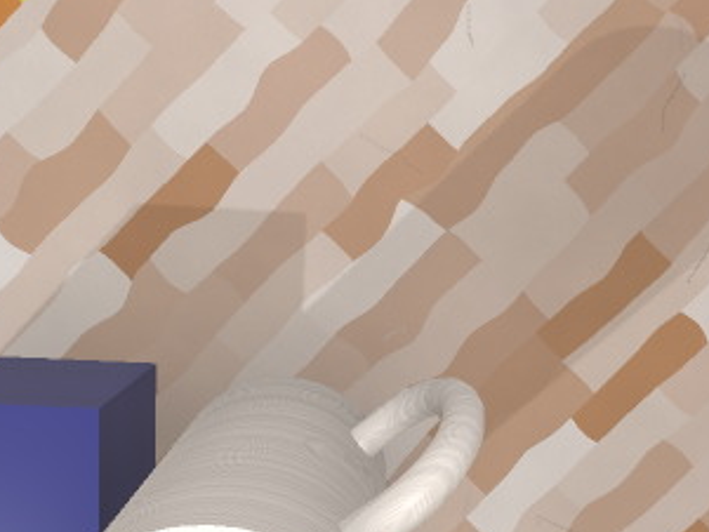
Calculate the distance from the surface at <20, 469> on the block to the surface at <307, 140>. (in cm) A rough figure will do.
12
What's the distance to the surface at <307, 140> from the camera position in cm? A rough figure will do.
23
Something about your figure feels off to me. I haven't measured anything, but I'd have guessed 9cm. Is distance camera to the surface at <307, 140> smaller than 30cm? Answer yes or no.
yes
